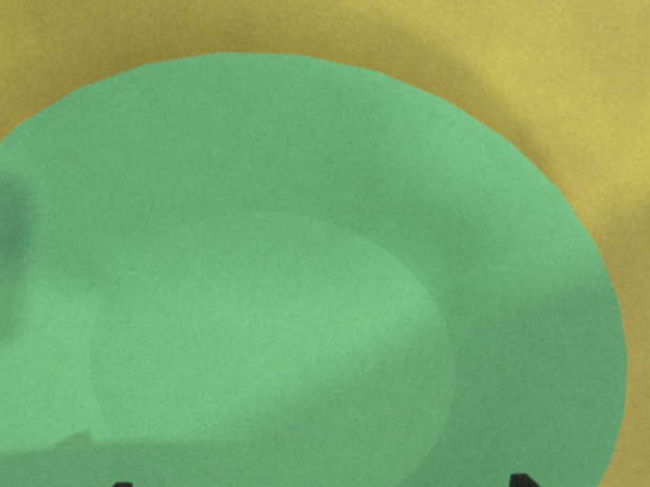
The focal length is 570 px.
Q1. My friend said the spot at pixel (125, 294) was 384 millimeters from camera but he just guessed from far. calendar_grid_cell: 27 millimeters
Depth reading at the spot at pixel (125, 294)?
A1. Approx. 179 millimeters

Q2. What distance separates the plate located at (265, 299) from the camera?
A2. Approx. 179 millimeters

